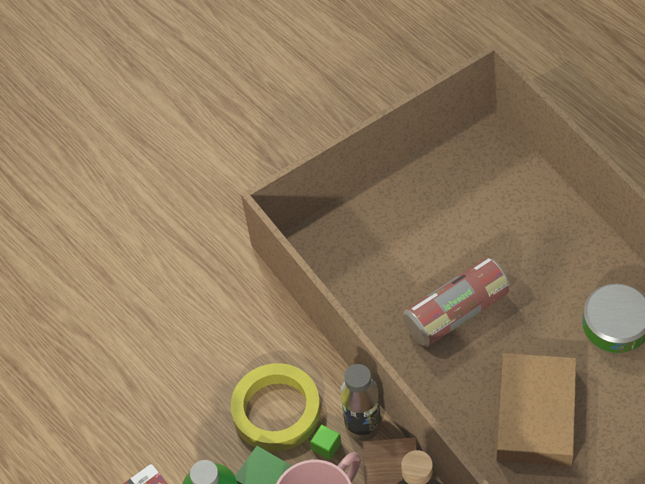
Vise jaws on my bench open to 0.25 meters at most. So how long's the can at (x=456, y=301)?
0.14 meters
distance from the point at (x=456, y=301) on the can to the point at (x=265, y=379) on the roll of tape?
0.25 meters
